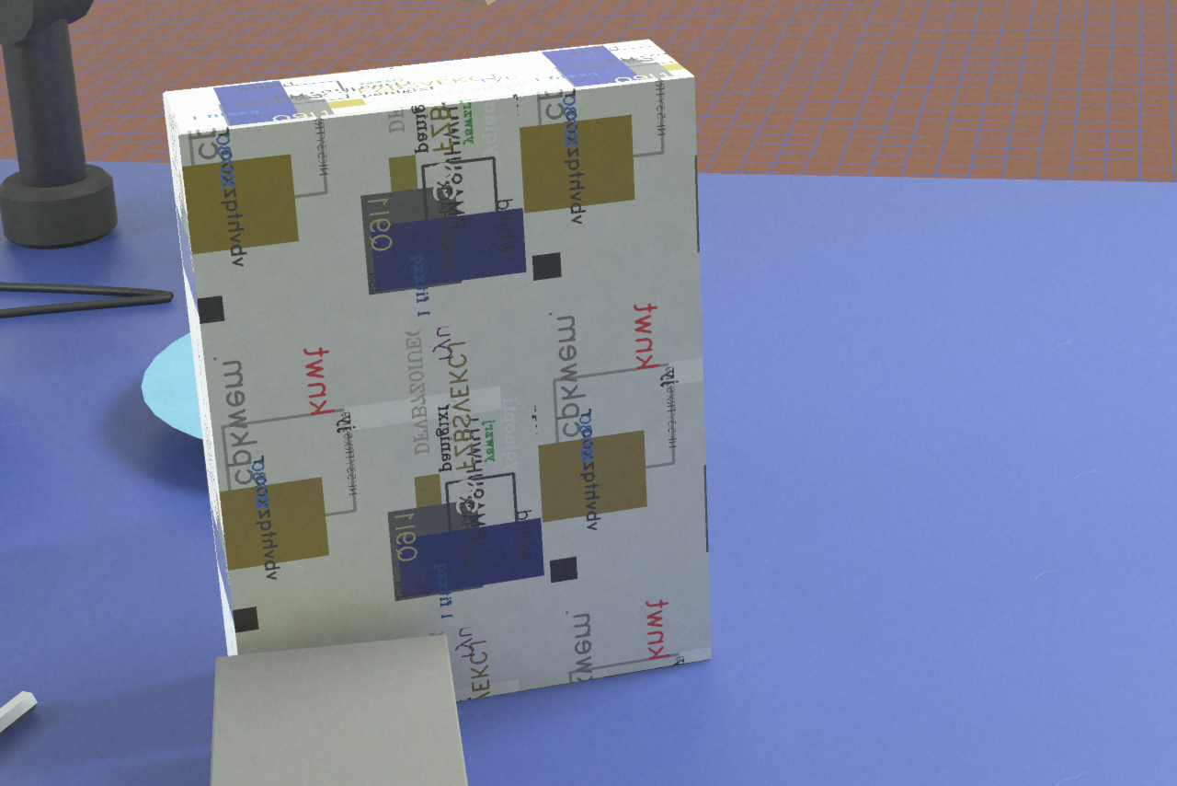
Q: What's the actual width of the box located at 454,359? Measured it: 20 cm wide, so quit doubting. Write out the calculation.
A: Real span: about 20.0 cm (your figure)
There's nothing to calculate: the width is 20.0 cm.
